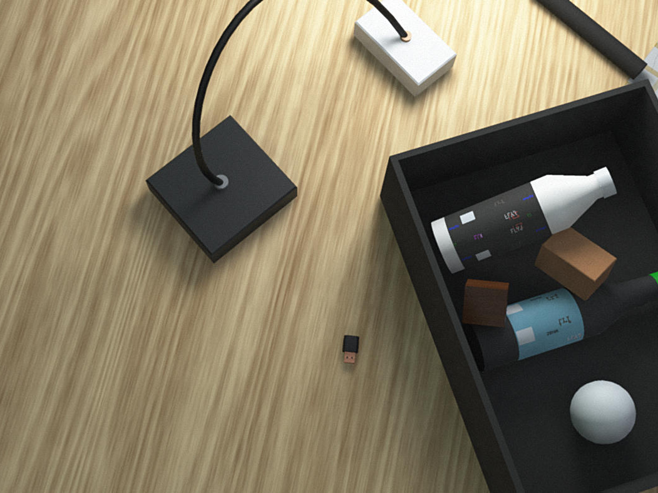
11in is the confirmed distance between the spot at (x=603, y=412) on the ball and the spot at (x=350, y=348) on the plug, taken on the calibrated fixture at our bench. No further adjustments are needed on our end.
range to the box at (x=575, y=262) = 40.6in
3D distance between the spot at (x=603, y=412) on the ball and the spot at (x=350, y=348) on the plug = 11in
